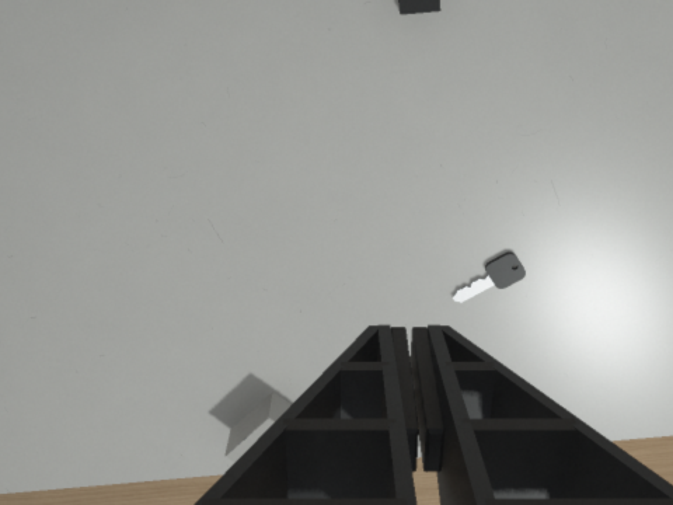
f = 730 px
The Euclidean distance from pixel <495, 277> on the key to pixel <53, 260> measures 26 cm.
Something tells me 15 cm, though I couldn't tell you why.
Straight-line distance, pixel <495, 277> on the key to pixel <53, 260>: 26 cm.
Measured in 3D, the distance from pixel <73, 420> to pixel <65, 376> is 4 cm.
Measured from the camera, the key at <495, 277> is 43 cm away.
